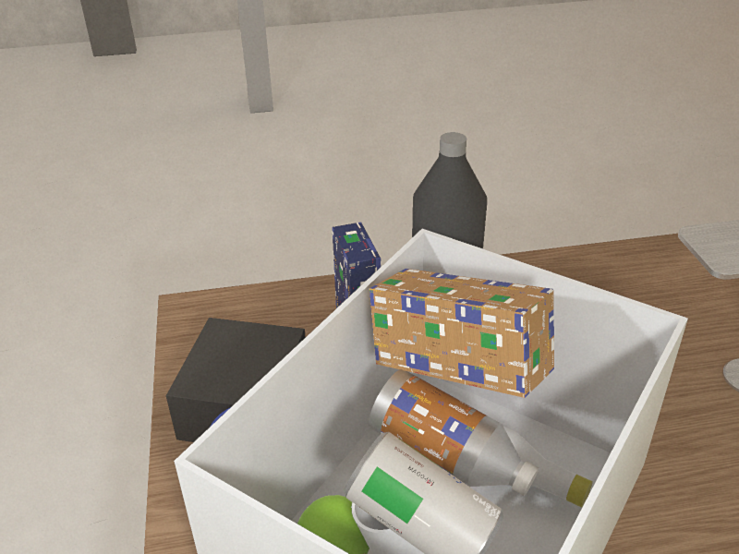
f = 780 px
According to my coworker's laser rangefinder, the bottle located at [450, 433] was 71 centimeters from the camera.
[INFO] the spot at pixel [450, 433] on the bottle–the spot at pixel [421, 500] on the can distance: 12 centimeters
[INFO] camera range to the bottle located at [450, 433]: 71 centimeters
